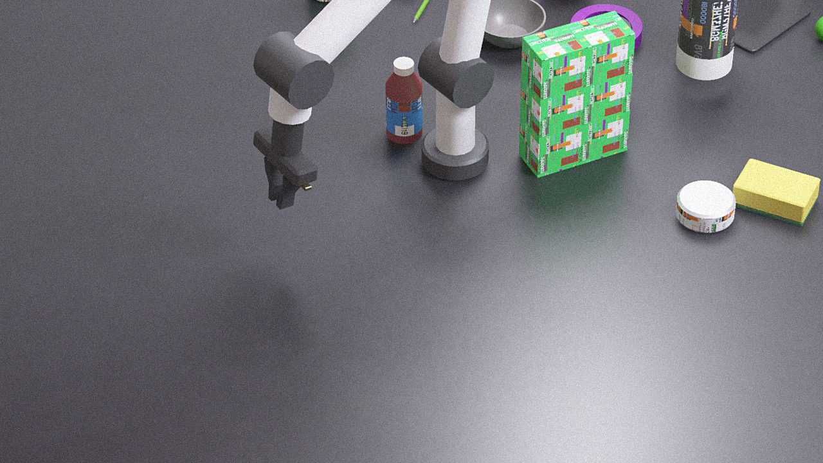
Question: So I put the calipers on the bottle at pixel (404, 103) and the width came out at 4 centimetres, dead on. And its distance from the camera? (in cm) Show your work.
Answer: True size = 4.0 cm (from the question)
Endpoints: (386, 100), (422, 100)
Apparent size = 422 − 386 = 36 px
Focal length ≈ 2440 px
Distance = focal length × true size / apparent size = 2440 × 4.0 / 36 = 271.1 cm
